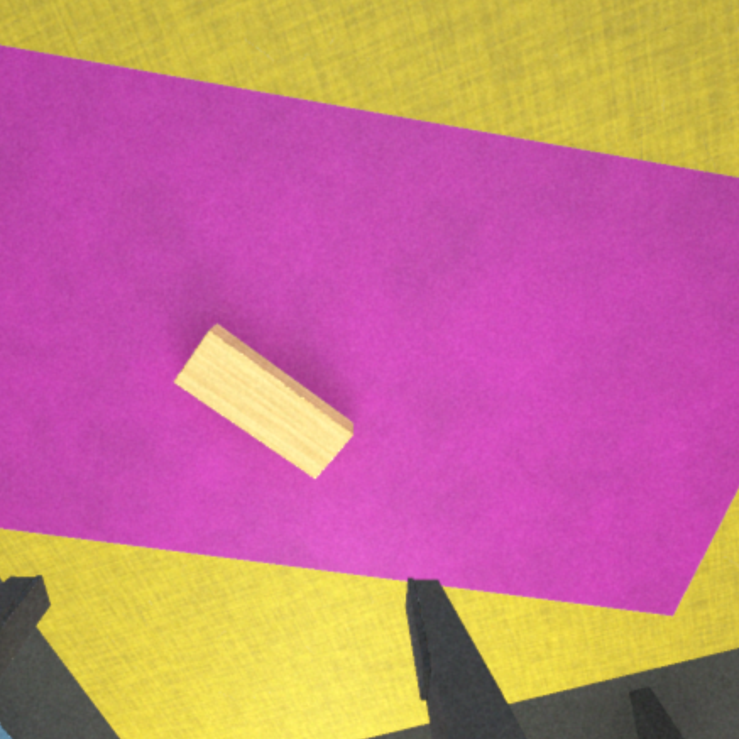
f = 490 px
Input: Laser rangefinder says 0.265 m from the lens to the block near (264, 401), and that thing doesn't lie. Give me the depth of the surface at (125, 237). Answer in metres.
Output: That's 0.255 m.
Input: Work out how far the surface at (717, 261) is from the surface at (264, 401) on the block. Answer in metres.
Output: I get 0.254 m.
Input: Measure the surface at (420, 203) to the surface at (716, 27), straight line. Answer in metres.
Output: I get 0.151 m.
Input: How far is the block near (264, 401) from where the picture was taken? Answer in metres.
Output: That's 0.265 m.
